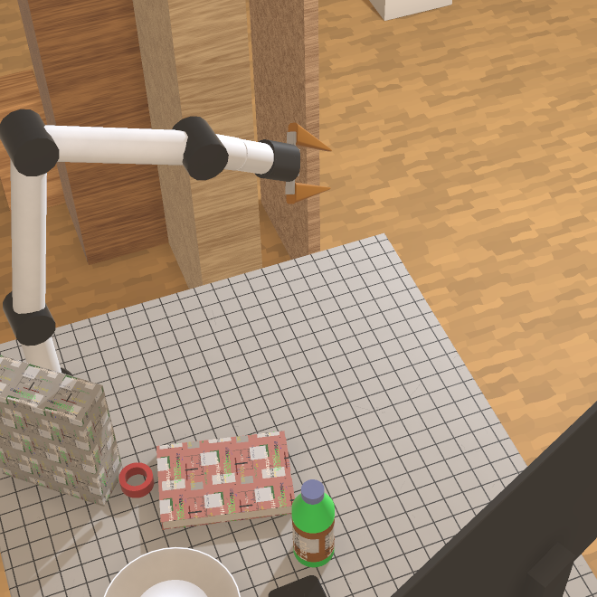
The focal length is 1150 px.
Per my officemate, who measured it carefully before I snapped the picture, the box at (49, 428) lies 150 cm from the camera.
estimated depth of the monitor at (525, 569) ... 122 cm
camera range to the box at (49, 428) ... 150 cm
